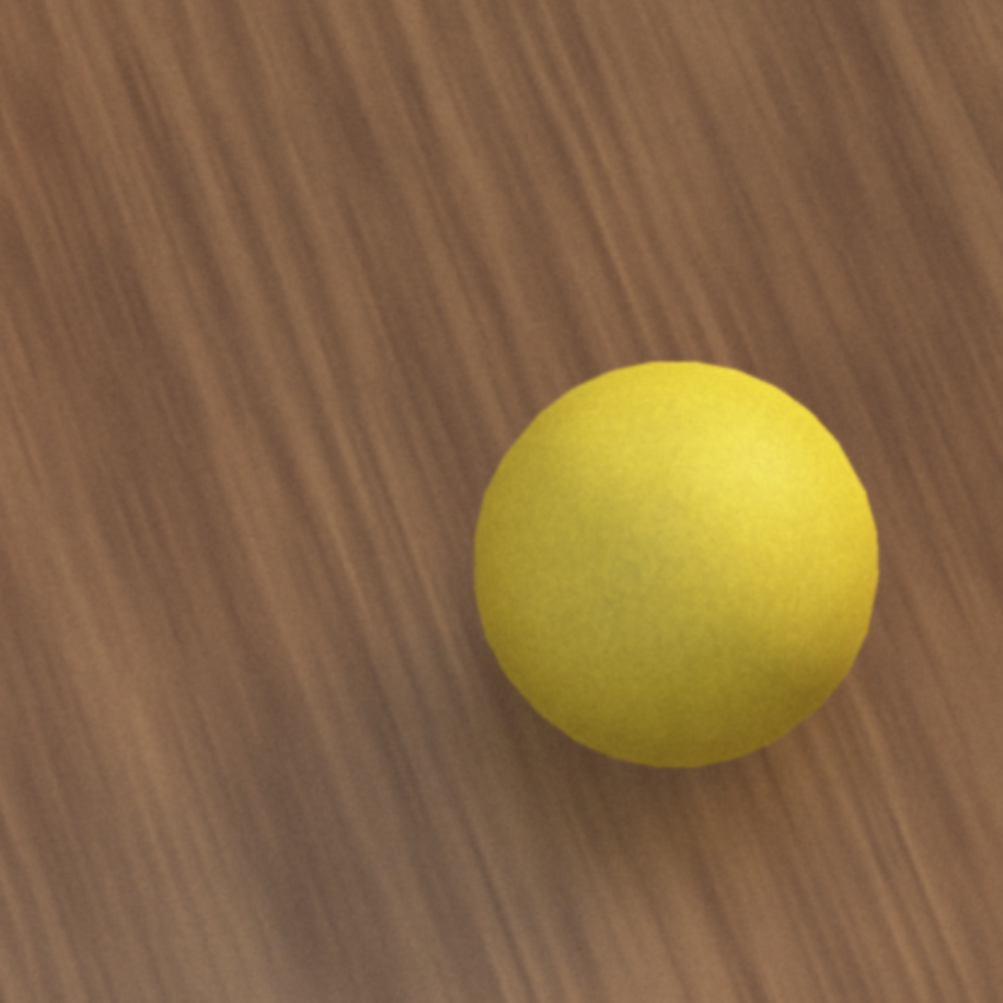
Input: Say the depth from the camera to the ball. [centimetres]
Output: 53.8 cm
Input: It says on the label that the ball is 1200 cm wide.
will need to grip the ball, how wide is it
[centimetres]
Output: 1200 cm can't be right. It looks like about 3.9 cm.
